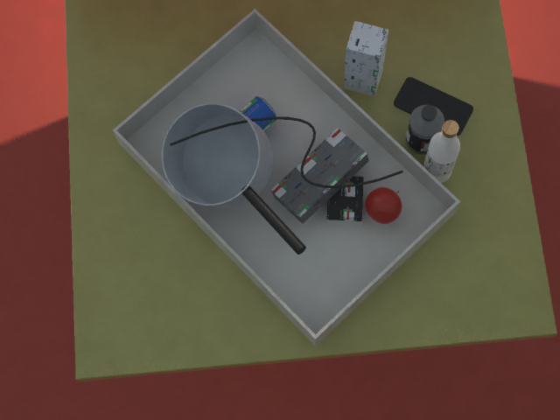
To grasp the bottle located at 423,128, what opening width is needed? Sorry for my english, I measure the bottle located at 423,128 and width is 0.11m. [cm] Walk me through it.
Real size = 11.0 cm (your figure)
No estimate is needed, so the answer is 11.0 cm.
